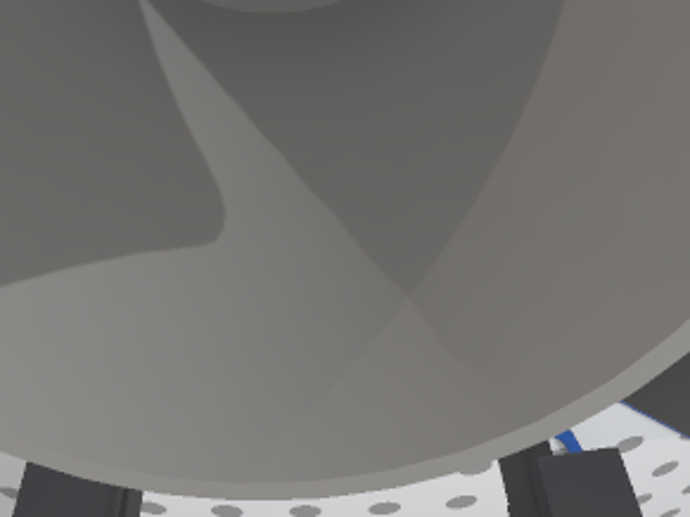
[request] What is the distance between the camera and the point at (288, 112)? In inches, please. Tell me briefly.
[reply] Along the camera's viewing axis, the point at (288, 112) is 3.1 inches out.
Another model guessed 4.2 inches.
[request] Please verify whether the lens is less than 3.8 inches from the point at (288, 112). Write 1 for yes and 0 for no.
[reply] 1
